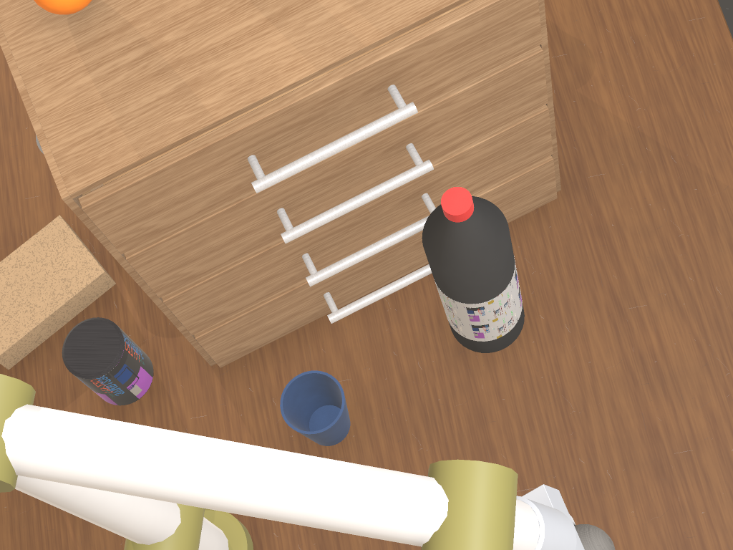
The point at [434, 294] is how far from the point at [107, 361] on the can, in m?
0.387
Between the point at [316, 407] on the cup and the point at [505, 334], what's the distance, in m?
0.235
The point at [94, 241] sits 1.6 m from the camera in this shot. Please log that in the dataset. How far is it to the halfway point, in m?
0.8
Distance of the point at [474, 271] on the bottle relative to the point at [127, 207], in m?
0.338
